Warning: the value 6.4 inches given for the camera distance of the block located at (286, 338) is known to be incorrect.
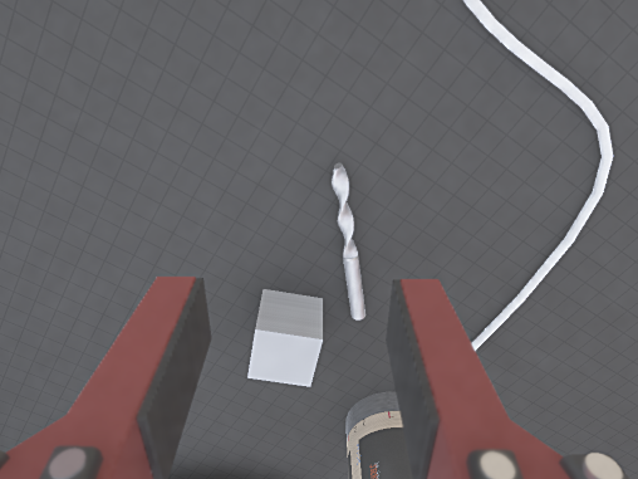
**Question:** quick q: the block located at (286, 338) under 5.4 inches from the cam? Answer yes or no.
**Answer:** no

